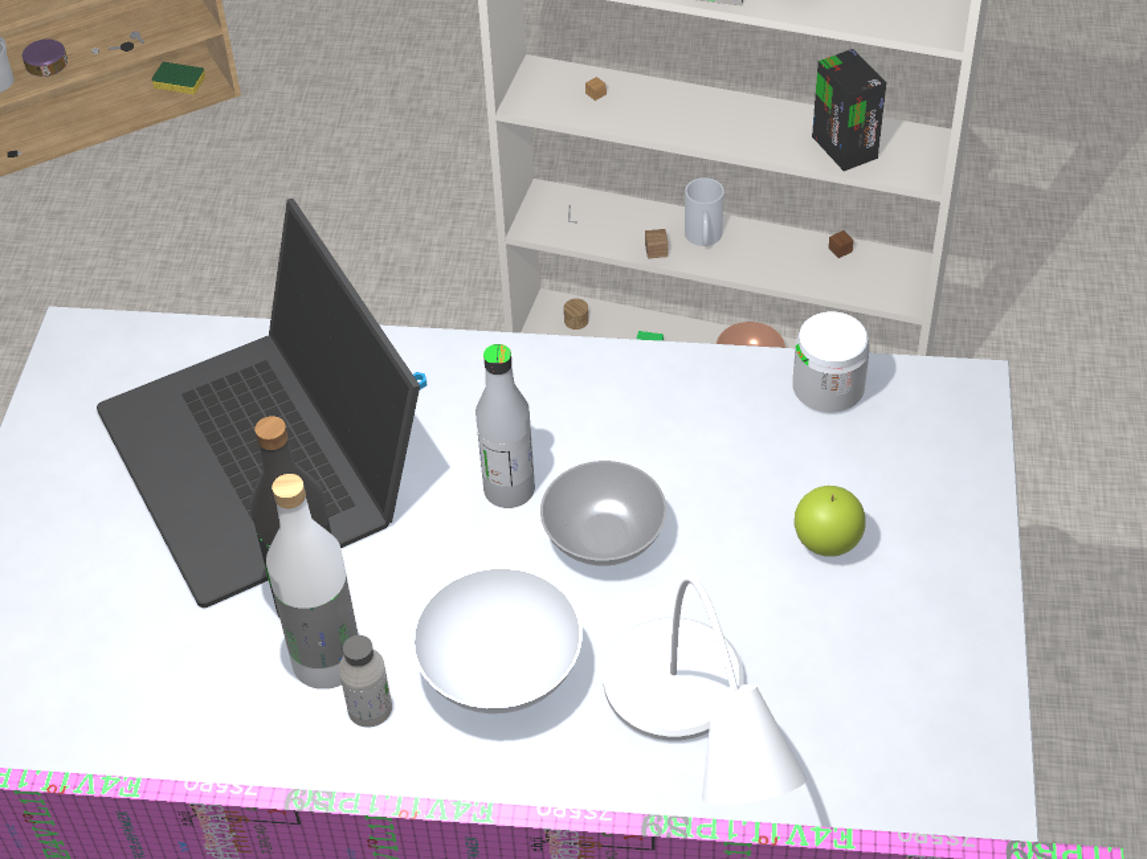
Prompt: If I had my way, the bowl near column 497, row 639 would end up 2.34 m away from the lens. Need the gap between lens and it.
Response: roughly 2.09 m

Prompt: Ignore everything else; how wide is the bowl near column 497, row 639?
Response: roughly 0.18 m

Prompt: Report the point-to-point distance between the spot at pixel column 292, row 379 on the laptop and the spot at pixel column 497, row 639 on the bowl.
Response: roughly 0.46 m

